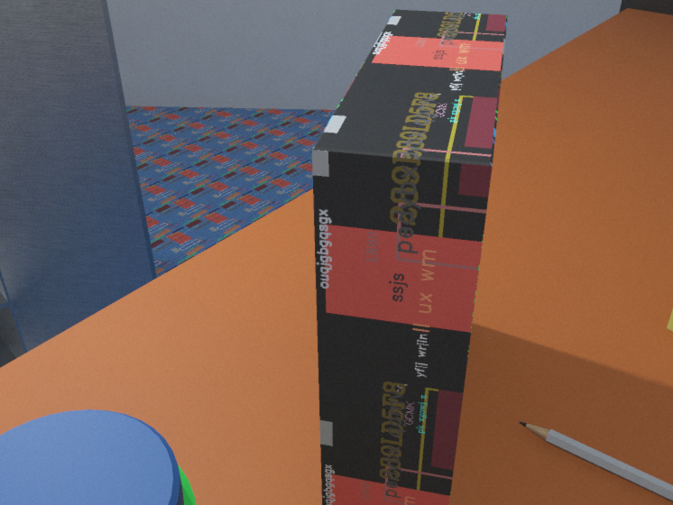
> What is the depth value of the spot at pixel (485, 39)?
Approximately 34.3 cm.
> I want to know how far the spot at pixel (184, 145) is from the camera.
Approximately 276 cm.
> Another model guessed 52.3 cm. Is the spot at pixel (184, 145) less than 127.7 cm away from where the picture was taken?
No.
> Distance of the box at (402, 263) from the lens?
Approximately 26.1 cm.
